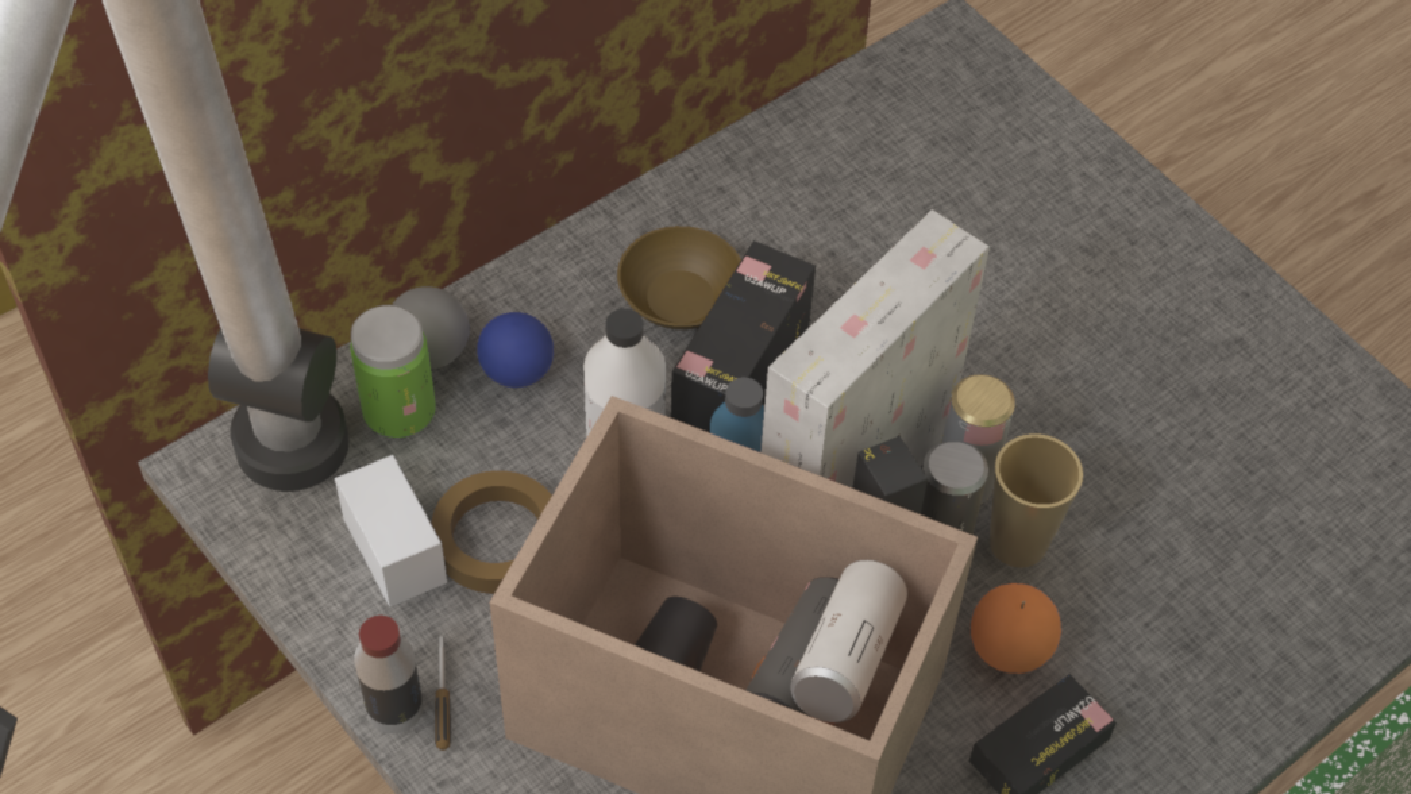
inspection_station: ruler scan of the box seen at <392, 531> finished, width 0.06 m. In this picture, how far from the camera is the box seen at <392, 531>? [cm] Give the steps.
Actual span = 6.0 cm (given)
Endpoints: (359, 546), (424, 513)
Span in the image = √((424 - 359)² + (546 - 513)²) = 73 px
Focal length ≈ 2120 px
Depth = focal length · actual span / span in the image = 2120 · 6.0 / 73 = 174.2 cm
